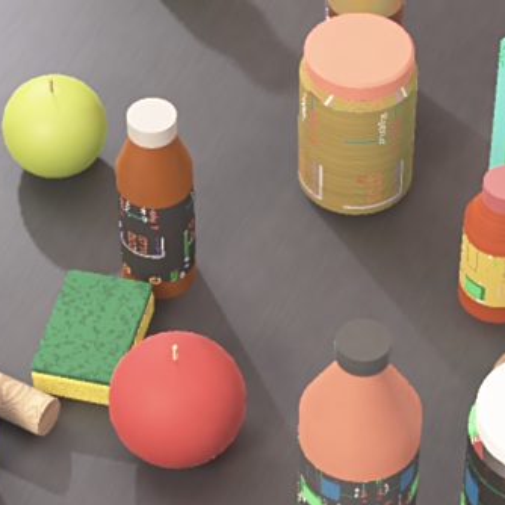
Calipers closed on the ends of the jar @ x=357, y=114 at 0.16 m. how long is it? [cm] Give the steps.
Actual span = 16.0 cm (as stated)
Answer: 16.0 cm
